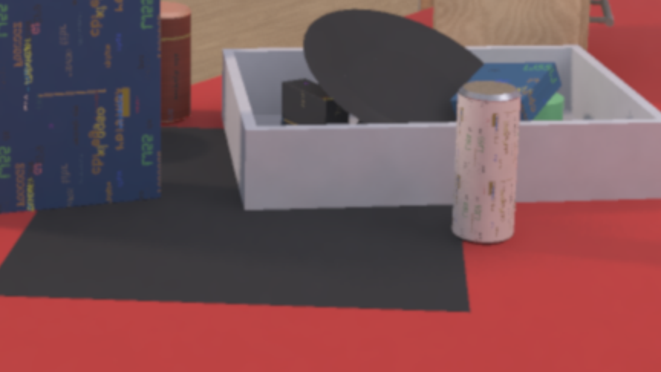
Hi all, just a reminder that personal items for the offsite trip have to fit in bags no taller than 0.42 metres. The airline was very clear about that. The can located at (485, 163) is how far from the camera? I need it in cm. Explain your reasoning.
Physical size ≈ 13.9 cm
Edges: (482, 244), (489, 82)
Size in pixels = sqrt((489 - 482)^2 + (244 - 82)^2) = 162 px
Focal length ≈ 1520 px
Depth = focal length * physical size / size in pixels = 1520 * 13.9 / 162 = 130.4 cm
